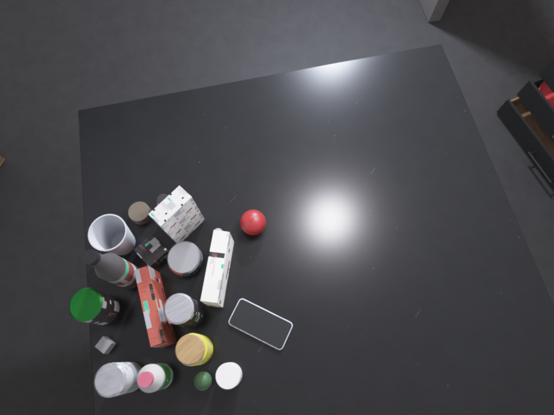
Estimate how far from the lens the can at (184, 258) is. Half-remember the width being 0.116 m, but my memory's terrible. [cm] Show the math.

Actual span ≈ 8.9 cm
Edge pixels: (172, 246), (197, 271)
Span in the image = sqrt((197 - 172)^2 + (271 - 246)^2) = 35 px
Focal length ≈ 410 px
Depth = focal length * actual span / span in the image = 410 * 8.9 / 35 = 104.3 cm
